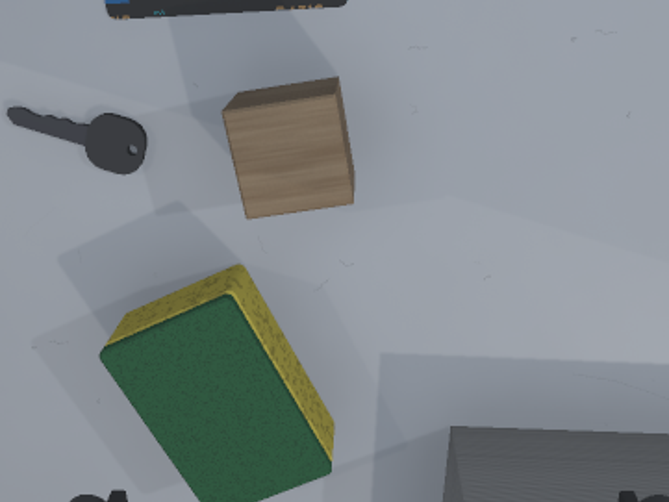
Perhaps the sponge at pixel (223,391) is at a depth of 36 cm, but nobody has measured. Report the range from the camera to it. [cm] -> The sponge at pixel (223,391) sits 29.3 cm from the camera.
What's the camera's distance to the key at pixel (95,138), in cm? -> Seen from the camera, the key at pixel (95,138) lies at a depth of 29.1 cm.
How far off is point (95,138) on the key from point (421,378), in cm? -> Straight-line distance, point (95,138) on the key to point (421,378): 16.6 cm.
